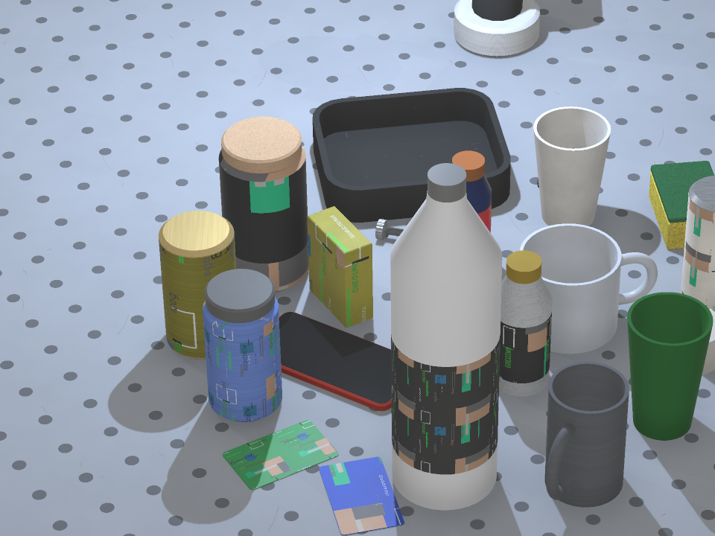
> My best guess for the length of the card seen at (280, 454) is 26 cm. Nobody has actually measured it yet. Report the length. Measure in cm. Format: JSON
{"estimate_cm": 8}
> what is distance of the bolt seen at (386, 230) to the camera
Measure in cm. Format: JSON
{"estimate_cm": 241}
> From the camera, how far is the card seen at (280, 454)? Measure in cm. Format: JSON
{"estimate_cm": 217}
